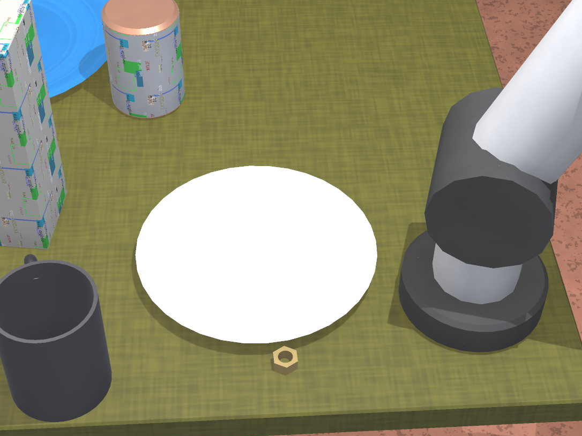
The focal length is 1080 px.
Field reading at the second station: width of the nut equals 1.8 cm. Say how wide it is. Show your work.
Actual size = 1.8 cm, as given
There's nothing to calculate: the width is 1.8 cm.
